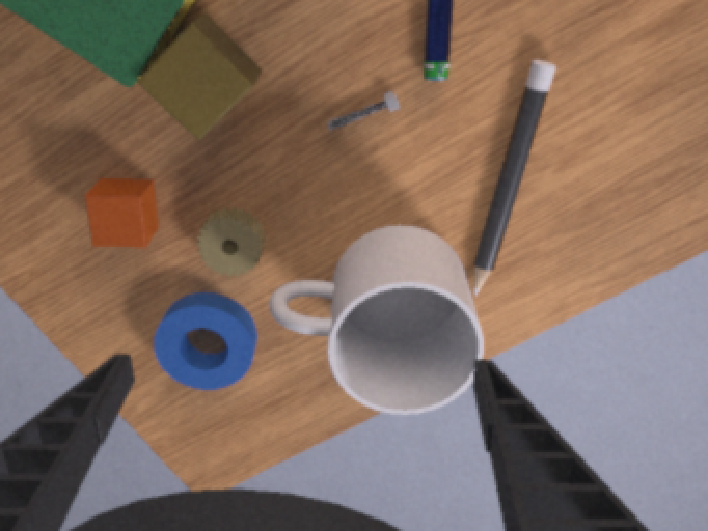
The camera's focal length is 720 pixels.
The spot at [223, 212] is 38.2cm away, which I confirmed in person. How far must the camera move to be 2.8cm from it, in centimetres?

That would be 35.4cm.

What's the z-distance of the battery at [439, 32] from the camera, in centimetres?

The depth is 33.7cm.

